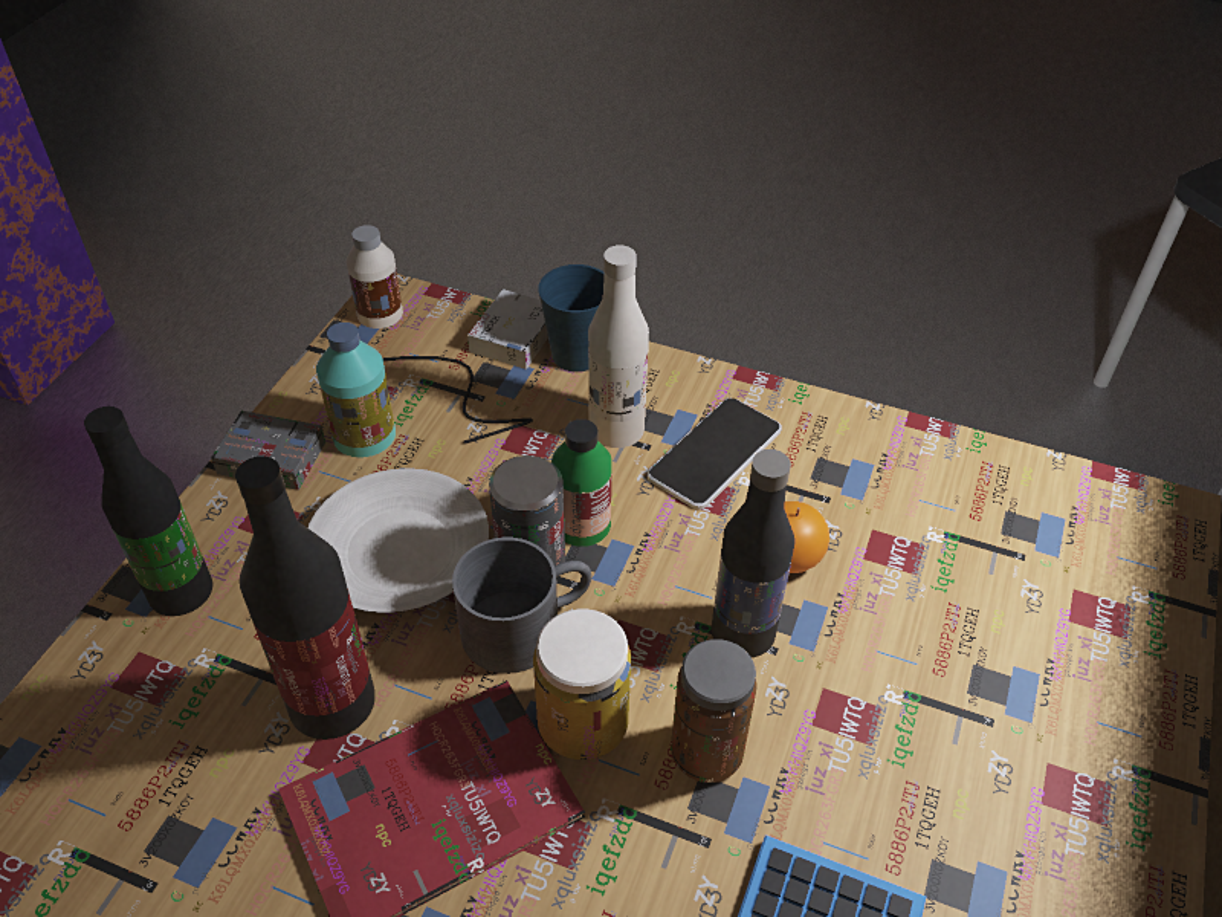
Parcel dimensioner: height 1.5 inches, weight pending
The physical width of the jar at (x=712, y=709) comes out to 2 inches.
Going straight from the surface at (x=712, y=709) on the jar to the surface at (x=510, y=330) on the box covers 23 inches.
